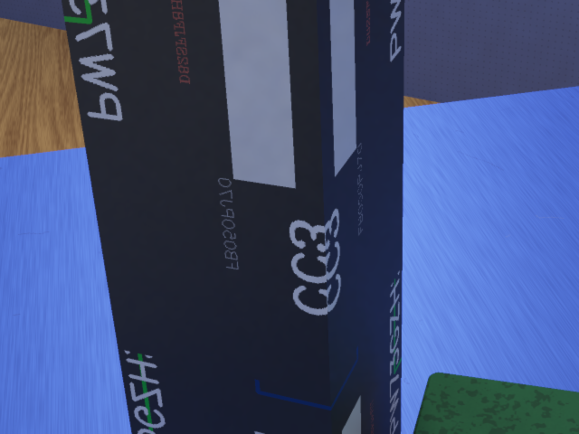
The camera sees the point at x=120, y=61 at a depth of 0.263 metres.
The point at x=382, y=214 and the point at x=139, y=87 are 0.088 metres apart.
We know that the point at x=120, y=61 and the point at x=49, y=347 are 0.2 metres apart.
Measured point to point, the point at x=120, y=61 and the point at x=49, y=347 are 0.2 metres apart.
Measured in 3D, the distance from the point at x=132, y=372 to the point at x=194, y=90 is 0.096 metres.
